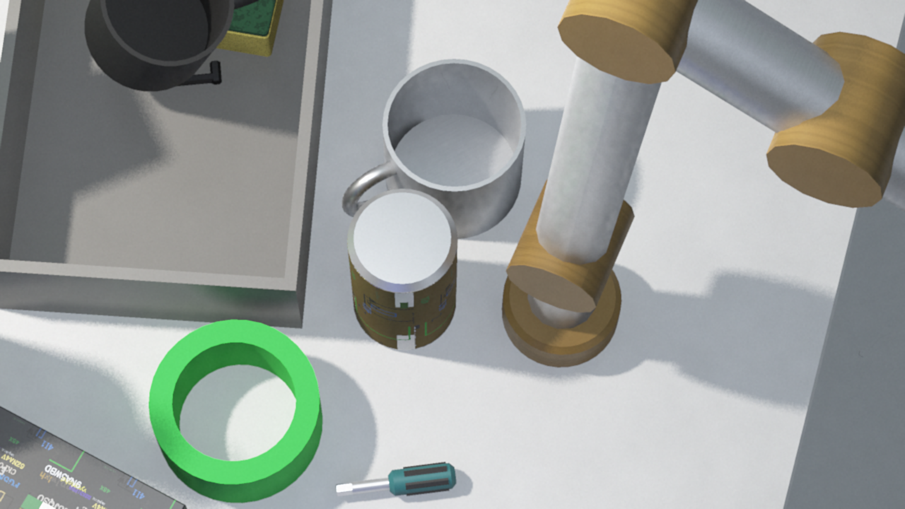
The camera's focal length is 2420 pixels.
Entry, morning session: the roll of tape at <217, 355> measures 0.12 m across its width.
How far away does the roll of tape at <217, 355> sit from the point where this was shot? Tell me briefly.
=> The depth is 1.75 m.
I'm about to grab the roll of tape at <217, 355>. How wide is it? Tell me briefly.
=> The stated value is 0.12 m.
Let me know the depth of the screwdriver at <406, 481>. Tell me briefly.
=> Depth: 1.73 m.
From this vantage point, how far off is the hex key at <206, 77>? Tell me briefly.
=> 1.85 m from the camera.
